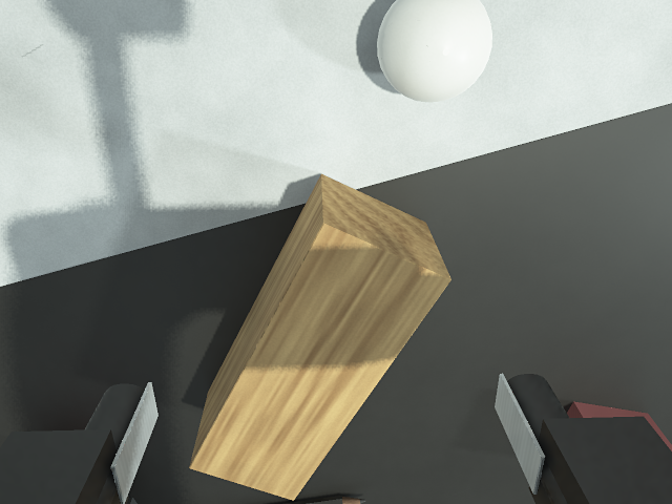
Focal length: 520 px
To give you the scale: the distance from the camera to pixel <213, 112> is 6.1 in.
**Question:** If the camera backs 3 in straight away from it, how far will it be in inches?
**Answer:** 9.1 in

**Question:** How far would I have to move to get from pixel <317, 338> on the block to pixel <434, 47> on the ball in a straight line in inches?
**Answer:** 3.2 in

